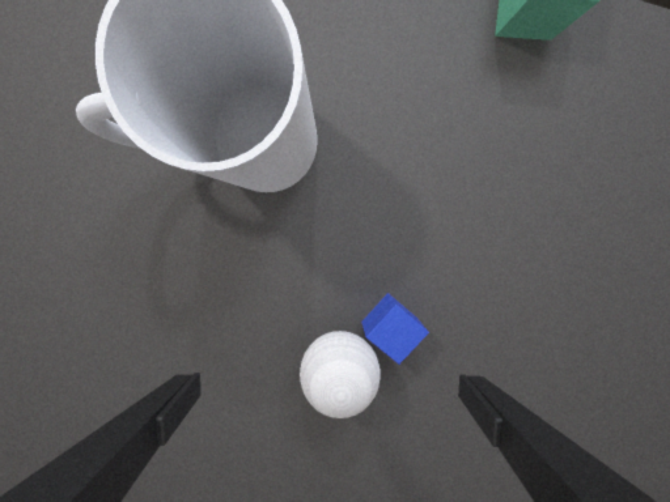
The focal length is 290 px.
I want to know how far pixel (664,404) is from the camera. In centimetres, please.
24.2 cm
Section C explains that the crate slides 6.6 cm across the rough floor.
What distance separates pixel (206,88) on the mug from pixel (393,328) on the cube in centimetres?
19.6 cm
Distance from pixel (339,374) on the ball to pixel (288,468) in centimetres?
13.5 cm
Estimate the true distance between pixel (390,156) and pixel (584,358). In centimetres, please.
22.9 cm
